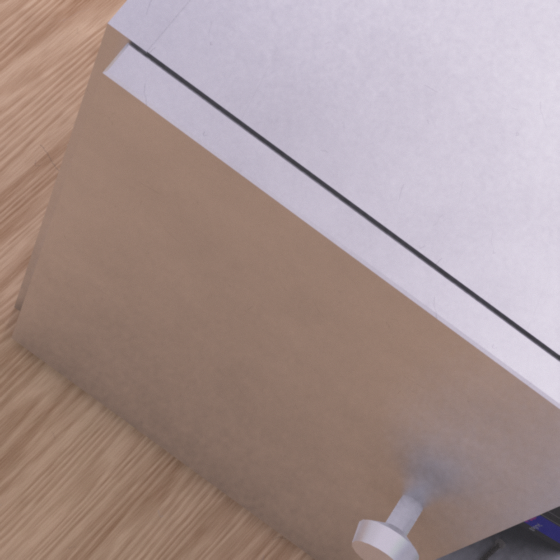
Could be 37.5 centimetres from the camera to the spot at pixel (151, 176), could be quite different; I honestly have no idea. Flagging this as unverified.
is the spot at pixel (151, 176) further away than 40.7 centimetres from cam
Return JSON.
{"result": true}
